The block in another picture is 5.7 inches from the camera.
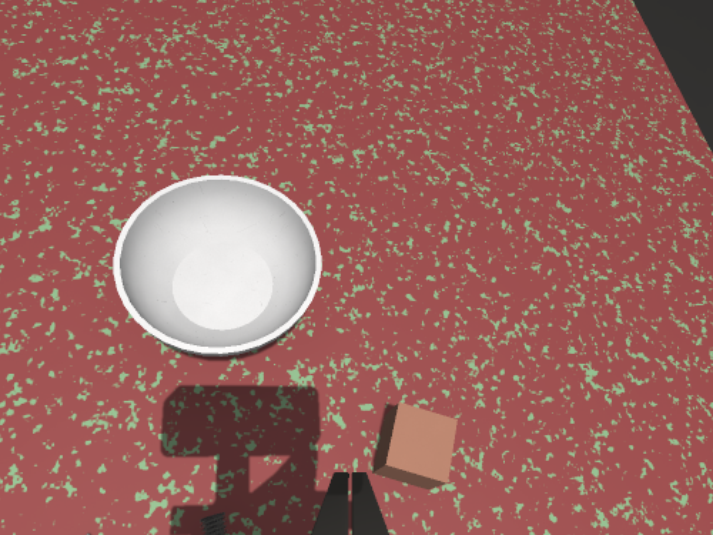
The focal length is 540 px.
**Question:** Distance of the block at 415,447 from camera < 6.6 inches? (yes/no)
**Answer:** No

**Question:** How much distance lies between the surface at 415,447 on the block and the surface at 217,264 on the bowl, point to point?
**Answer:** That's roughly 5.9 inches.

